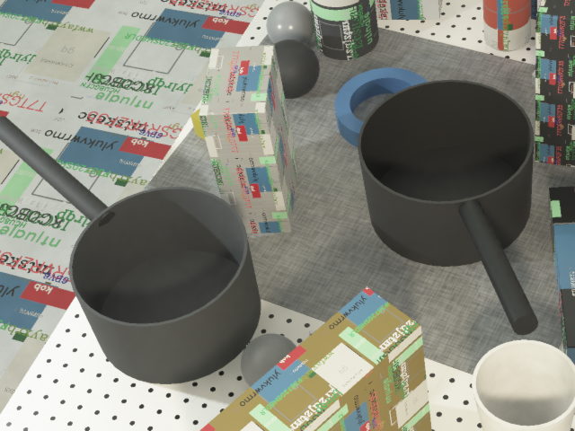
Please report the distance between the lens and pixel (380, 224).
Roughly 123.7 centimetres.
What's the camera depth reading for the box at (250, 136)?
Roughly 118.5 centimetres.
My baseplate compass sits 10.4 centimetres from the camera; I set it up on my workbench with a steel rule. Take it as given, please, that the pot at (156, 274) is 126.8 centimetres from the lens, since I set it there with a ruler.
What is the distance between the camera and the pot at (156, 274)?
126.8 centimetres.
